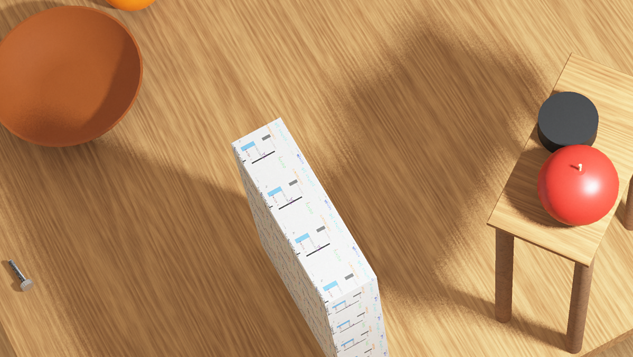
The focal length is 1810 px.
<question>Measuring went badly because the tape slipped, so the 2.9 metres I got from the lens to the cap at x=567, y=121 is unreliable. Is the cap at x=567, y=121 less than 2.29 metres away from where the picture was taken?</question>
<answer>yes</answer>
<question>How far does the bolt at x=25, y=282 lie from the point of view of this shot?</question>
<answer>approximately 1.98 metres</answer>
